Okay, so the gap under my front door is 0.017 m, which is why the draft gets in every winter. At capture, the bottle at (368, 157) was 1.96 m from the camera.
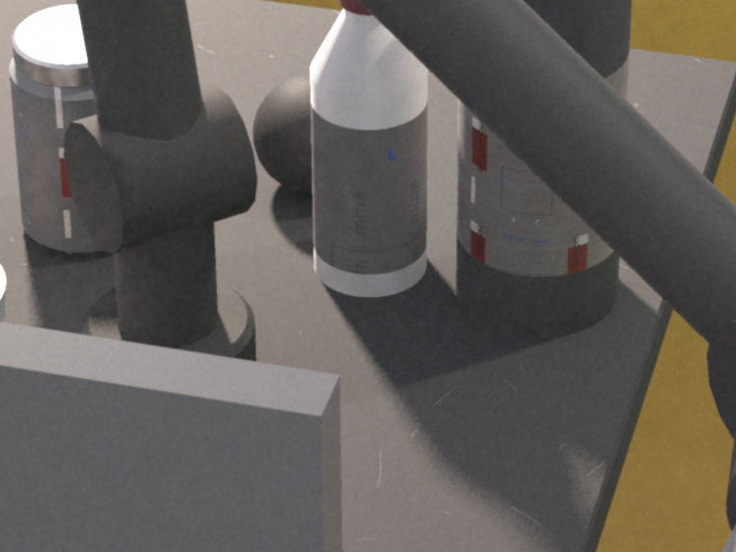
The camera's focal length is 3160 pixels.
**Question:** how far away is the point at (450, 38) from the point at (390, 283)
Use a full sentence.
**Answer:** Going straight from the point at (390, 283) to the point at (450, 38) covers 0.36 m.

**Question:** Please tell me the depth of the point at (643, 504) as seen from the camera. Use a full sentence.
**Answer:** Seen from the camera, the point at (643, 504) lies at a depth of 2.74 m.

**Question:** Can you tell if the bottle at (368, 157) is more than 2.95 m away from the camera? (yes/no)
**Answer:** No

